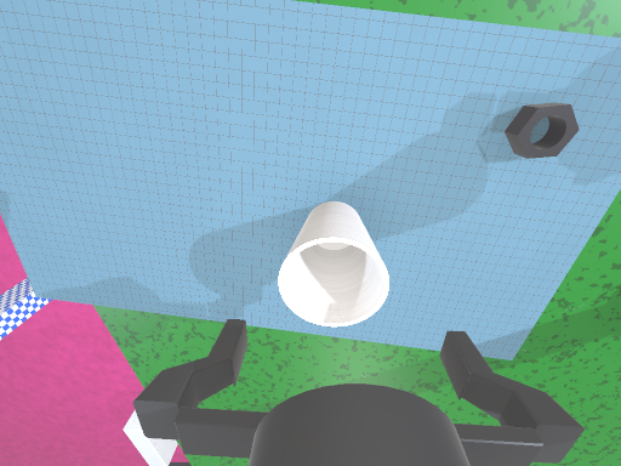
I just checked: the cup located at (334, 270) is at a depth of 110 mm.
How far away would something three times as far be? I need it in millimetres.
330 mm

